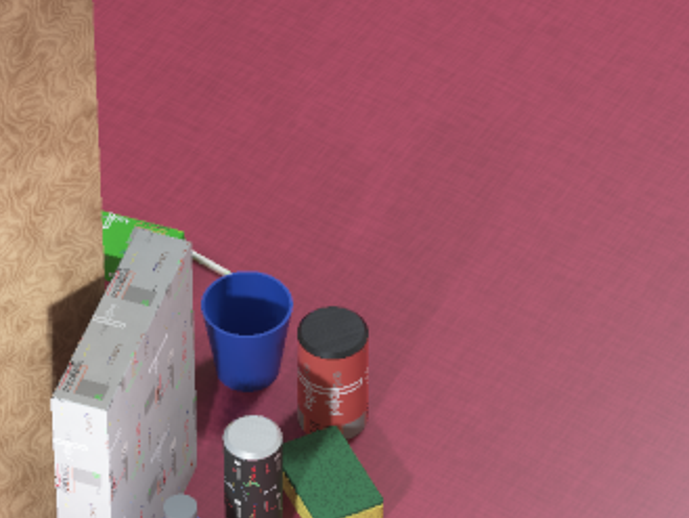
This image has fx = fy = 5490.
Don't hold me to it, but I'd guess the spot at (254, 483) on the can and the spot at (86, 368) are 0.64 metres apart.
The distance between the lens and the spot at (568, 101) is 5.42 metres.
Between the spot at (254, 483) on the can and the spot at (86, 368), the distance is 0.25 metres.
